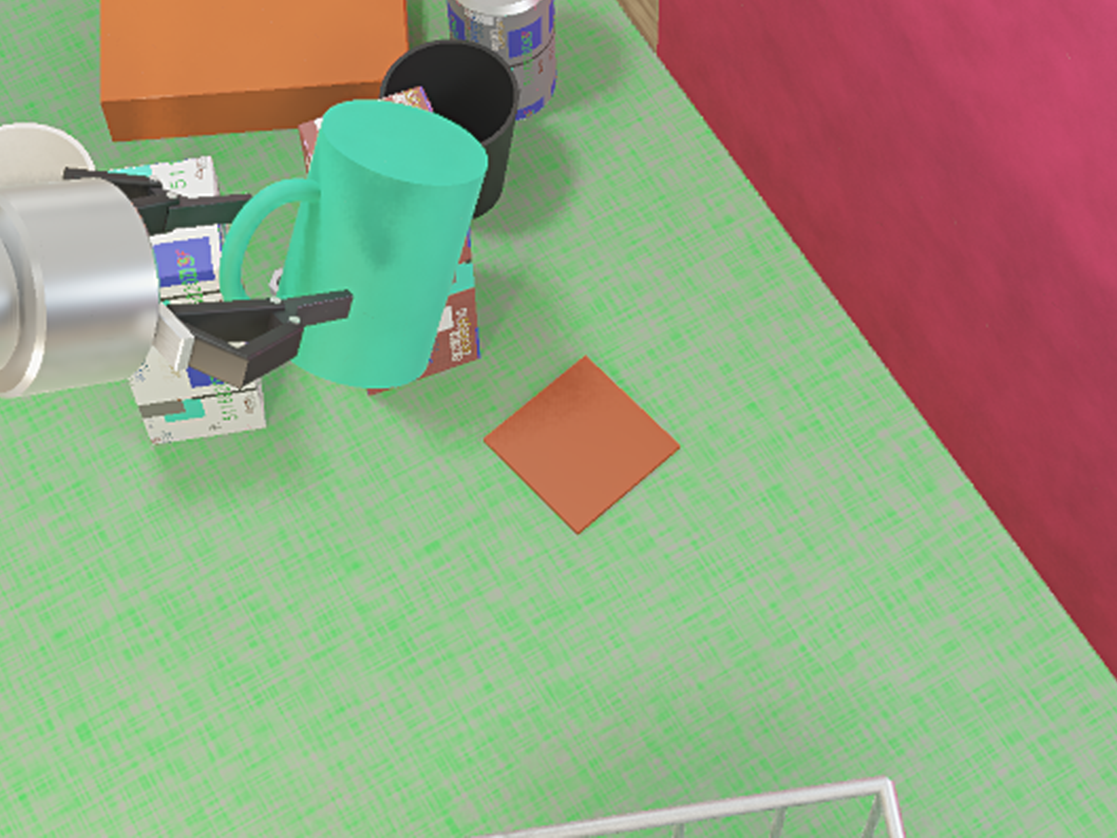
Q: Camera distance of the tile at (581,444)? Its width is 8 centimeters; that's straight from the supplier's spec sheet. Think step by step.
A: True span ≈ 8.0 cm (from the question)
Edge pixels: (533, 491), (627, 397)
Span in the image = √((627 − 533)² + (491 − 397)²) = 133 px
Focal length ≈ 2360 px
Depth = focal length × true span / span in the image = 2360 × 8.0 / 133 = 142.0 cm
